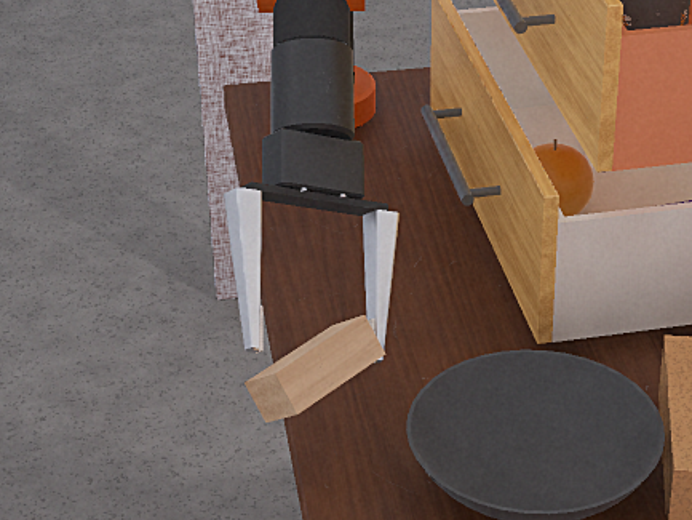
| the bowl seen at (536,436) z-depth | 1.25 metres. |
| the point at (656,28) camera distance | 1.2 metres. |
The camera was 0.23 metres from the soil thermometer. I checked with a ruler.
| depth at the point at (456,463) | 1.22 metres. |
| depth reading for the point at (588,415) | 1.25 metres. |
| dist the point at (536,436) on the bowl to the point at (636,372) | 0.12 metres. |
